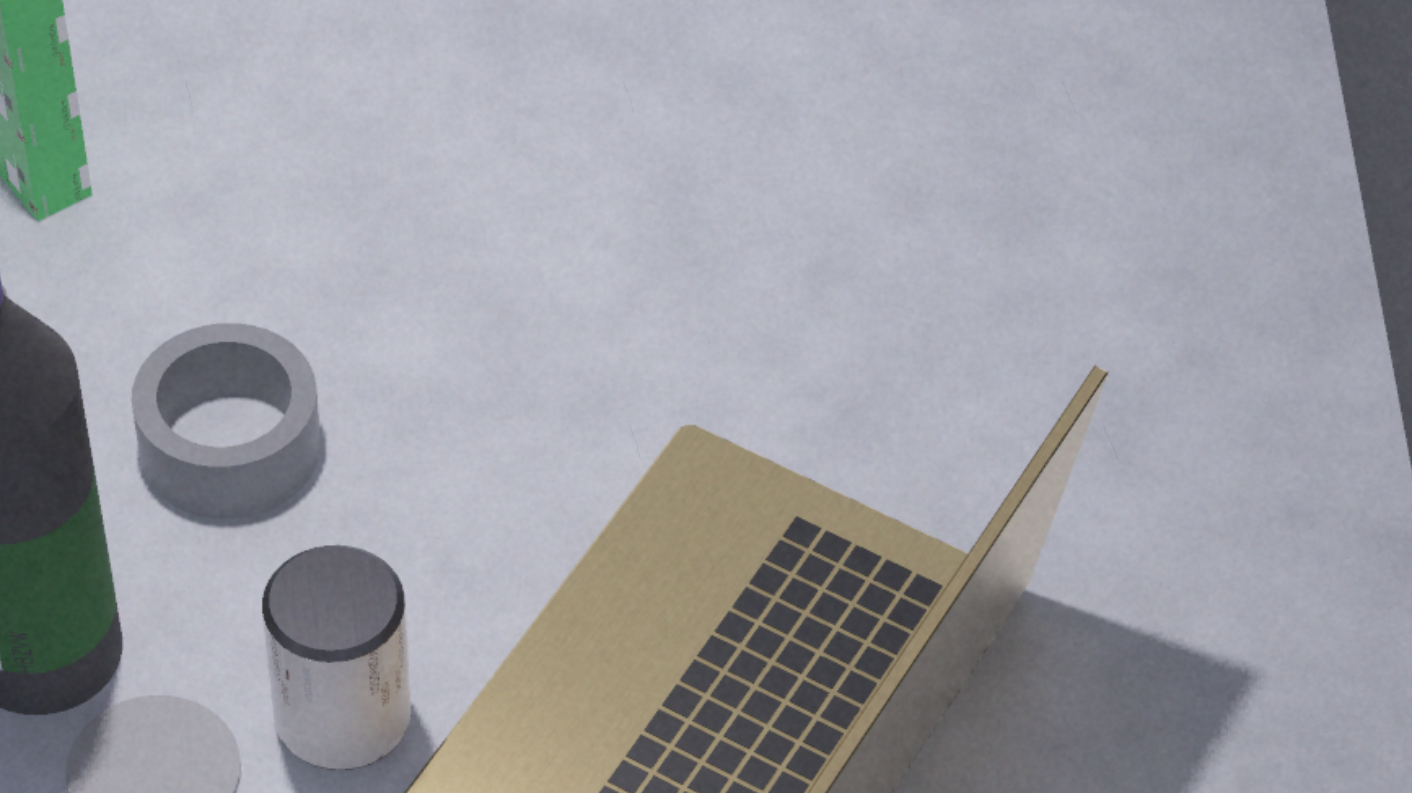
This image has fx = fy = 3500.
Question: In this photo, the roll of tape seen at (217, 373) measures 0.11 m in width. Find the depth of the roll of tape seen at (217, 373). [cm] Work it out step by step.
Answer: Actual span = 11.0 cm (given)
Opposite edges: (137, 433), (316, 408)
Apparent span = sqrt((316 - 137)^2 + (433 - 408)^2) = 181 px
Depth = focal length * actual span / apparent span = 3500 * 11.0 / 181 = 212.7 cm
